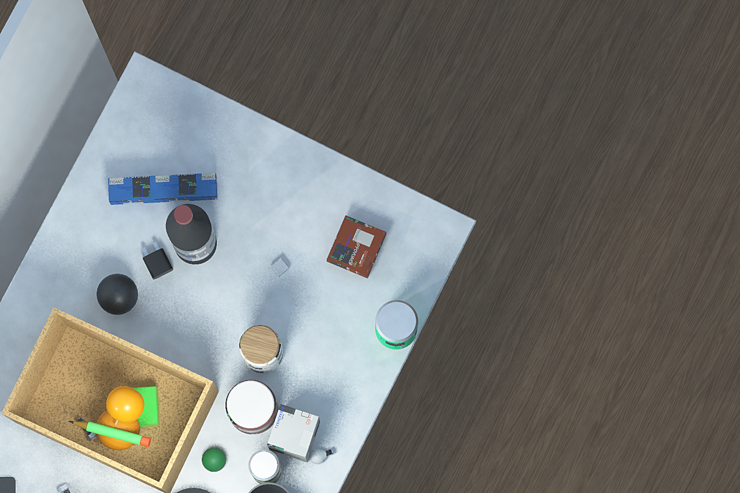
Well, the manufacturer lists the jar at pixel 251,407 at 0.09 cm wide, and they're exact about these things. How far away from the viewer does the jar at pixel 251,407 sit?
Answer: It's about 4.29 meters away.
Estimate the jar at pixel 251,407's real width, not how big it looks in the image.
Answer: I think there's been a mix-up: it looks like 0.09 meters, not 0.09 cm.
